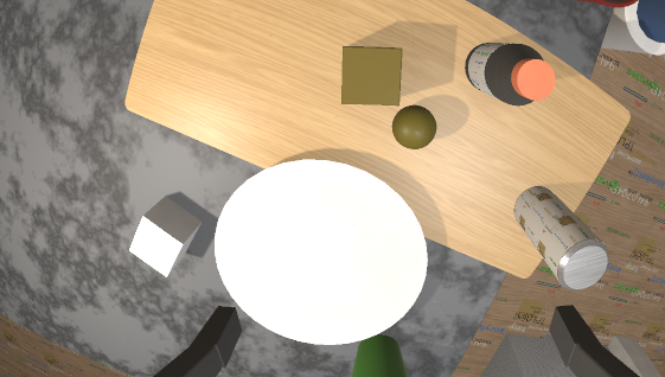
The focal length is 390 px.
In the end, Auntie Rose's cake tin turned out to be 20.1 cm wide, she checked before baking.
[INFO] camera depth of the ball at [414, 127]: 34.5 cm.
